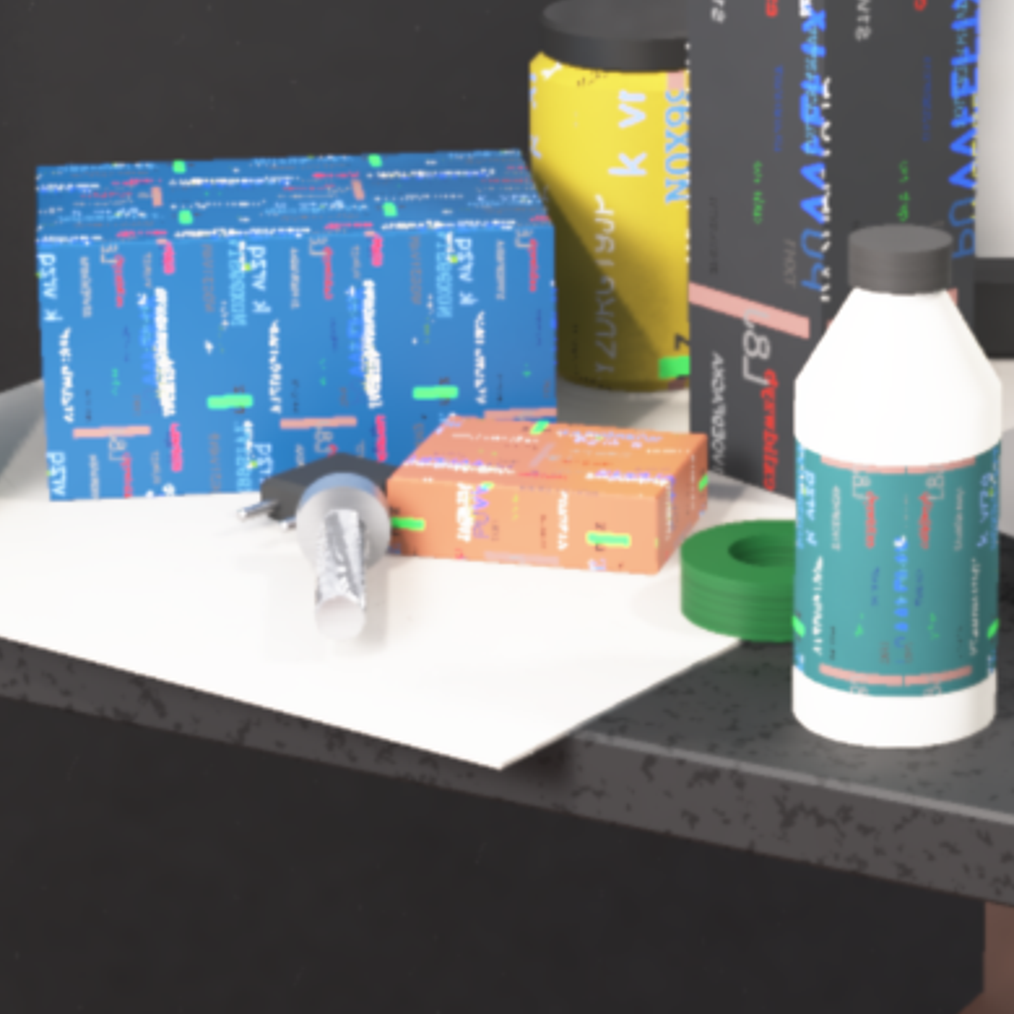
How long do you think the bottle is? Approximately 15 centimetres.
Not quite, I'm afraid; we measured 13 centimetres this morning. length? You said it's 13 centimetres.
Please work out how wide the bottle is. 5 centimetres
